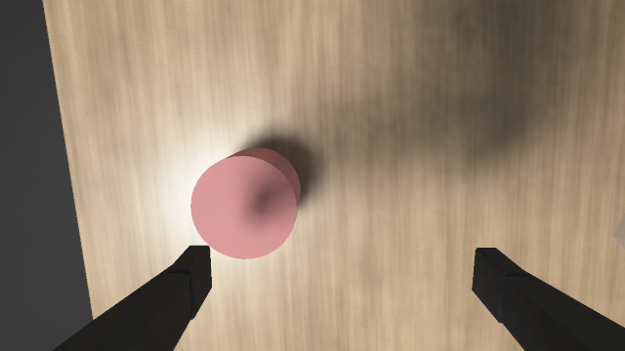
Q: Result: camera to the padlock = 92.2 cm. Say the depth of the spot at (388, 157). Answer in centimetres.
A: ~21.9 cm.
